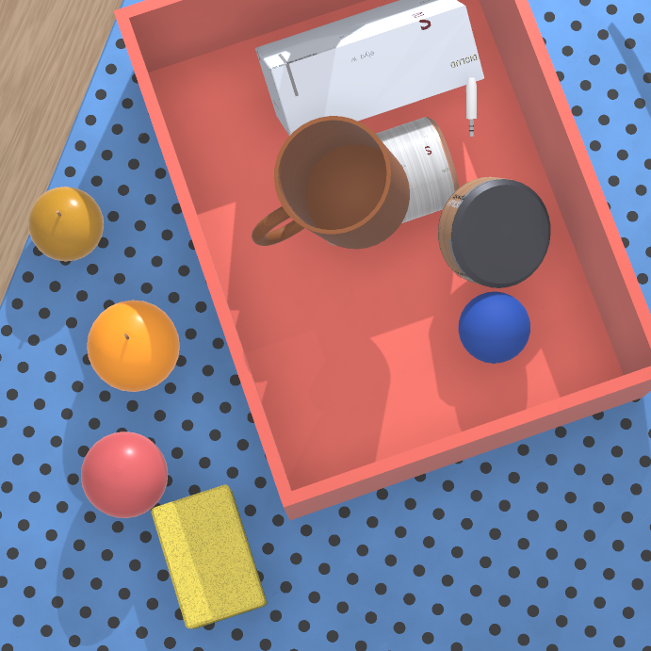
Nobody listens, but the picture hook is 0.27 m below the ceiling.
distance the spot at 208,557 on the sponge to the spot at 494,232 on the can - 0.333 m.
